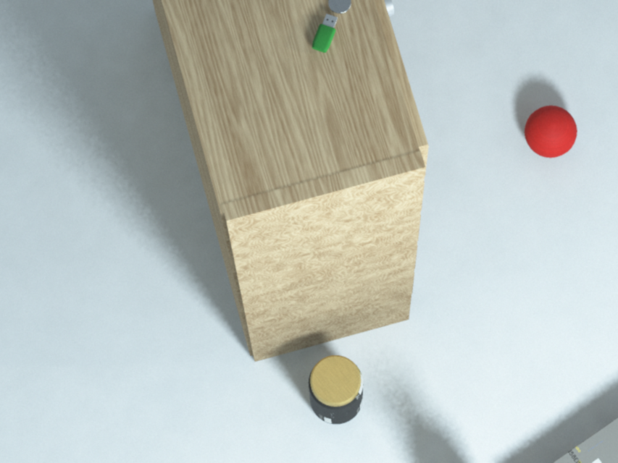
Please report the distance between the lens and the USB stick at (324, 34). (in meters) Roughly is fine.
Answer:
I'd estimate 2.2 m.
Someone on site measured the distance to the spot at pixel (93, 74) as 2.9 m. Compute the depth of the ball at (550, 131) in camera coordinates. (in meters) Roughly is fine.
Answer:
It's 2.8 m away.
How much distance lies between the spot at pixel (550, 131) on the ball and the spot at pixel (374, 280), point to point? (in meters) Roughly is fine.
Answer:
I get 0.4 m.
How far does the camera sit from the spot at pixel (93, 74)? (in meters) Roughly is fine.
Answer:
According to the information above, 2.9 m.
